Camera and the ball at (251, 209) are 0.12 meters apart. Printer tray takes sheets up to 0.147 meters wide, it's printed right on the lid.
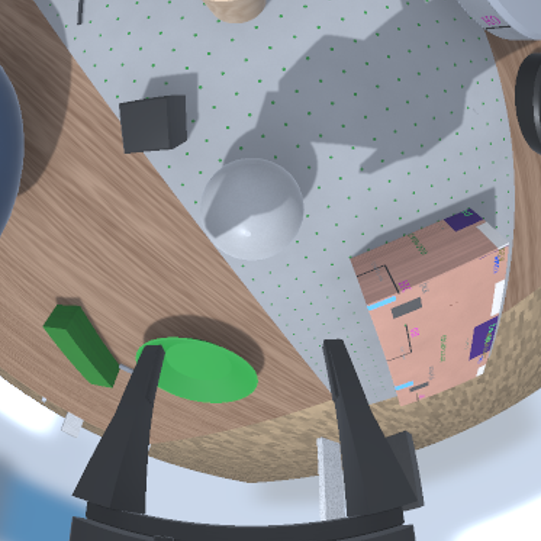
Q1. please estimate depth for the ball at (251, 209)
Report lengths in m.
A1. 0.12m

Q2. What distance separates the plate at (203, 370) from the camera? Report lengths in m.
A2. 0.303m

